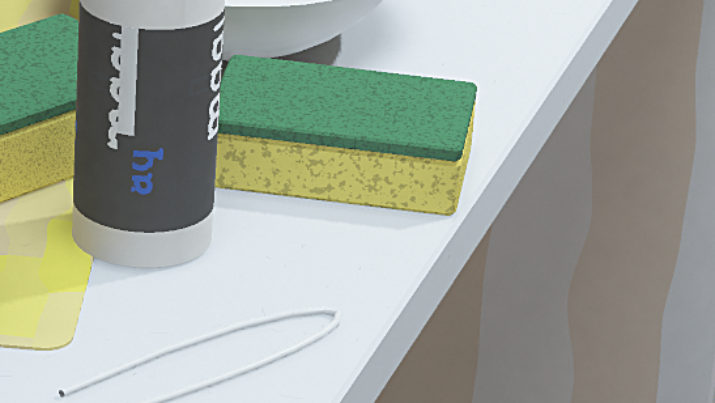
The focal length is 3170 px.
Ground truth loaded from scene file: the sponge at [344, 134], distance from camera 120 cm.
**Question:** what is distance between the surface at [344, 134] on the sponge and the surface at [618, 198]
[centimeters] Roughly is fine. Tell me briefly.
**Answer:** It comes to 73 cm.

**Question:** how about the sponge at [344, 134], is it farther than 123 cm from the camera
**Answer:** no

